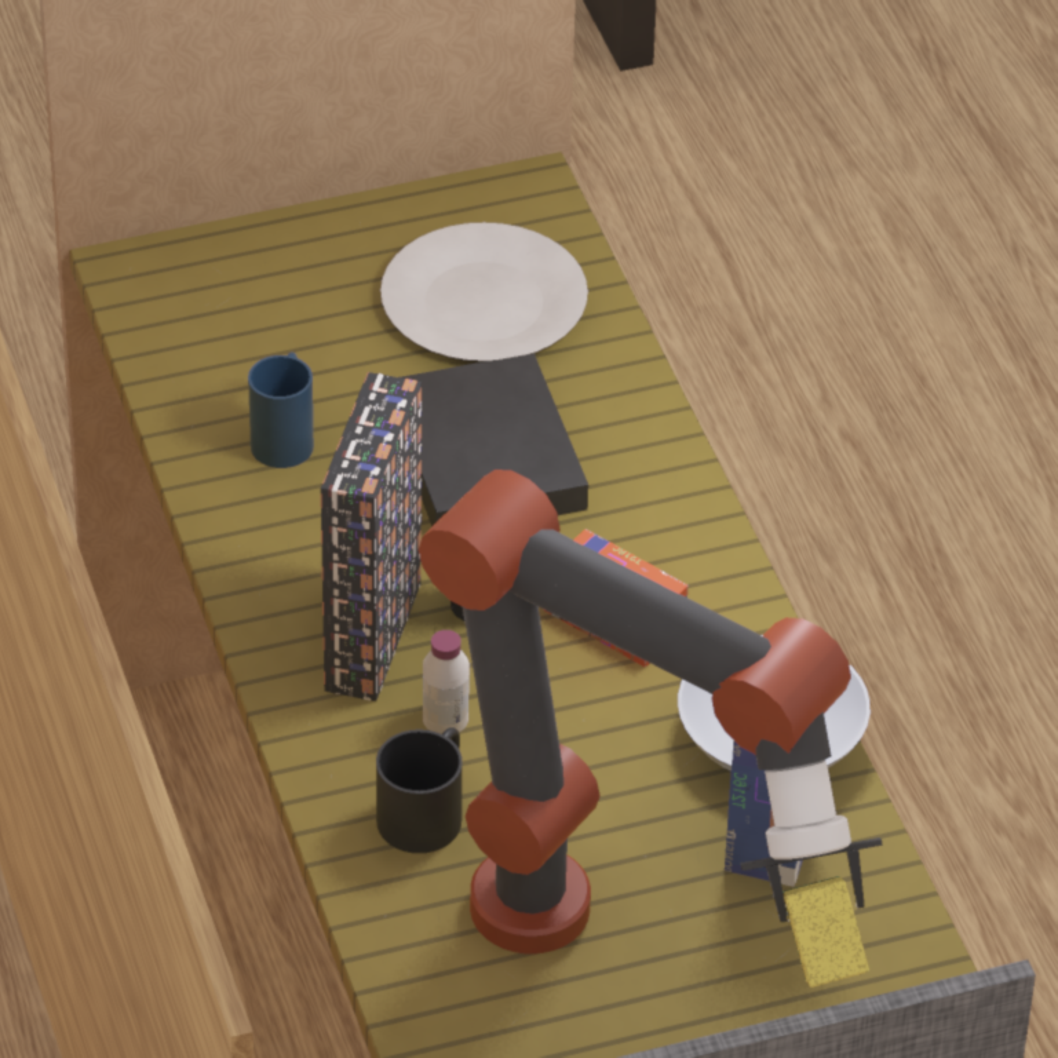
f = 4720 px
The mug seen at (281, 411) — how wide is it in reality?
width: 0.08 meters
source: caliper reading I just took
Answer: 0.08 meters
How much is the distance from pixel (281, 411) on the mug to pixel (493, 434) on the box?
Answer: 0.28 meters
